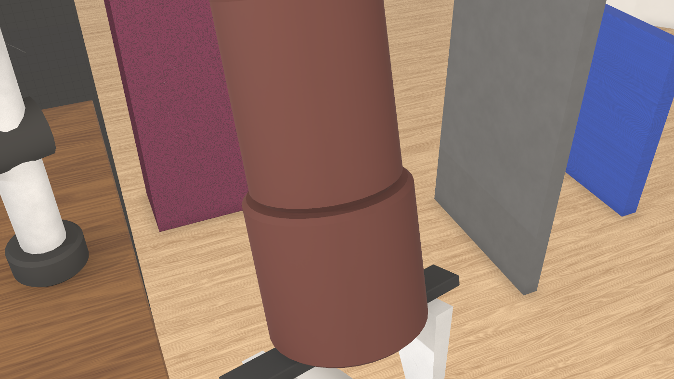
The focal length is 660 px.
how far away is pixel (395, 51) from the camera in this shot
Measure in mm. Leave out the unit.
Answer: 3061
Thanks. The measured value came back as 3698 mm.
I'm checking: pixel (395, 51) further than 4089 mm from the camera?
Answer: no
